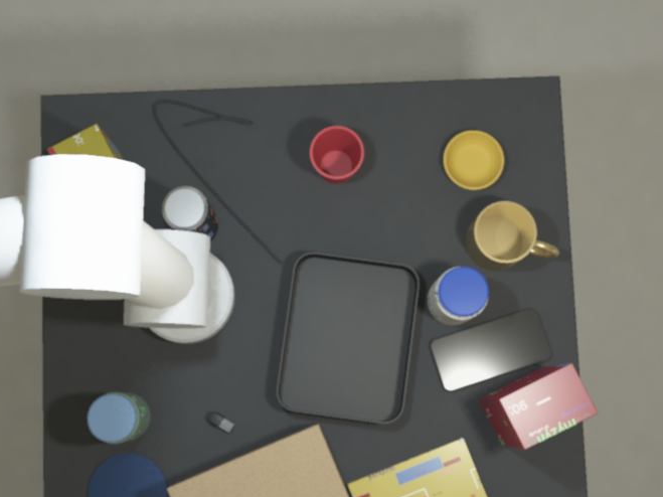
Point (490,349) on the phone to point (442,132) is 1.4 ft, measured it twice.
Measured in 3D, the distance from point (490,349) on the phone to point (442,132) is 1.4 ft.
